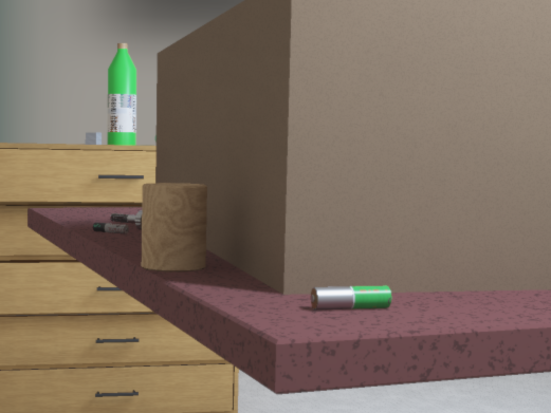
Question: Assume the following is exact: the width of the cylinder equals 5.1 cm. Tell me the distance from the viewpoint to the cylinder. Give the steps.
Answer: Physical size = 5.1 cm (given)
Endpoints: (142, 227), (205, 227)
Size in pixels = 205 - 142 = 63 px
Focal length ≈ 900 px
Depth = focal length * physical size / size in pixels = 900 * 5.1 / 63 = 72.9 cm
